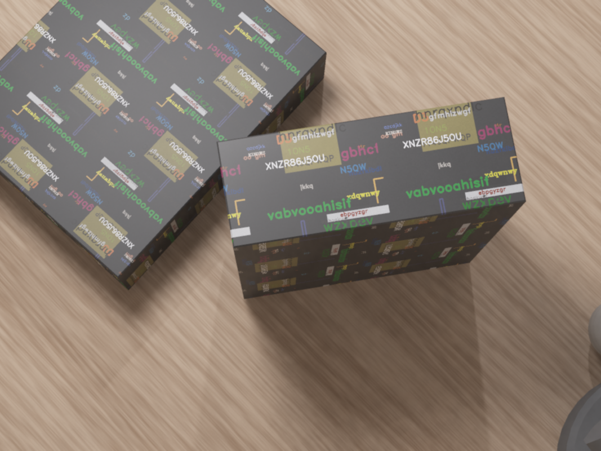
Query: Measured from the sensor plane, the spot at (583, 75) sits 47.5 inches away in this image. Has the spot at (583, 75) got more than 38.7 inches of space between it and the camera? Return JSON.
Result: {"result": true}
